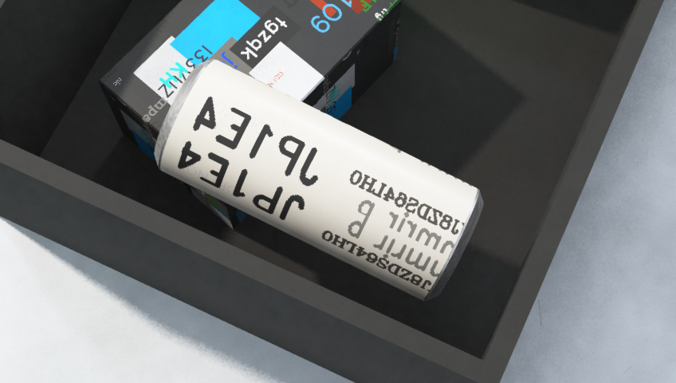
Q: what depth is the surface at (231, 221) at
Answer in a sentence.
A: Its depth is about 581 mm.
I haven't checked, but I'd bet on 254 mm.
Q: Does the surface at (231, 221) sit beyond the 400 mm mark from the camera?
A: yes
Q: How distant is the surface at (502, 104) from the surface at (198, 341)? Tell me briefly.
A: About 195 mm, straight-line.
